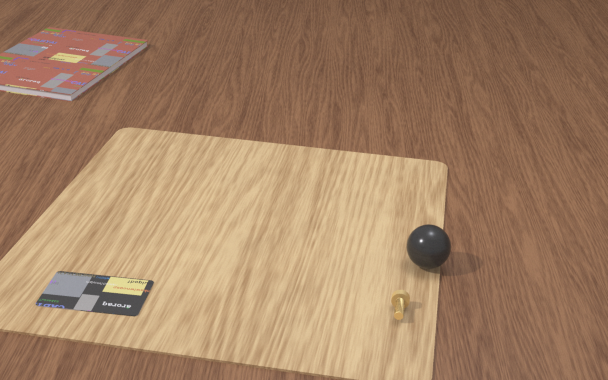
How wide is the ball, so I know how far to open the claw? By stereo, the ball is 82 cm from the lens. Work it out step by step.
Distance ≈ 82.0 cm (your figure)
Opposite edges: (413, 262), (444, 231)
Apparent size = sqrt((444 - 413)^2 + (262 - 231)^2) = 44 px
Focal length ≈ 930 px
Real size = distance * apparent size / focal length = 82.0 * 44 / 930 = 3.9 cm
